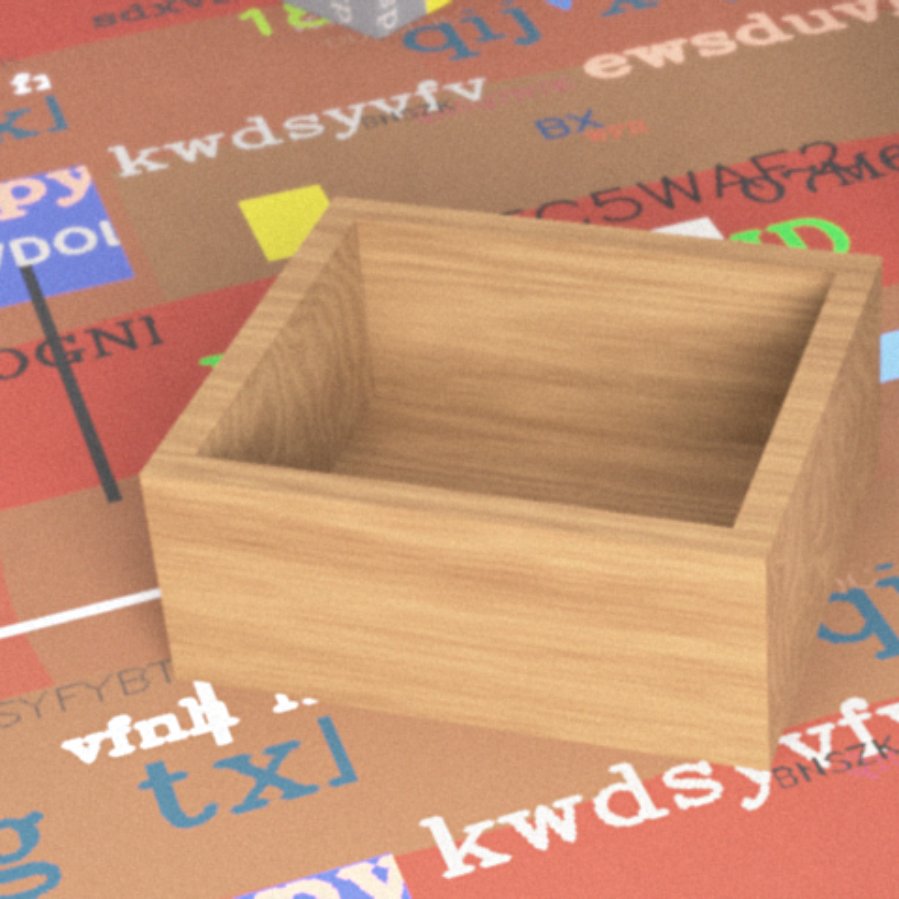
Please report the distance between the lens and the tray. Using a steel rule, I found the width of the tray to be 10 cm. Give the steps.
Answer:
Physical size ≈ 10.0 cm, as given
Edges: (183, 413), (854, 519)
Apparent size = √((854 − 183)² + (519 − 413)²) = 679 px
Focal length ≈ 2780 px
Distance from the camera = focal length × physical size ÷ apparent size = 2780 × 10.0 ÷ 679 = 40.9 cm
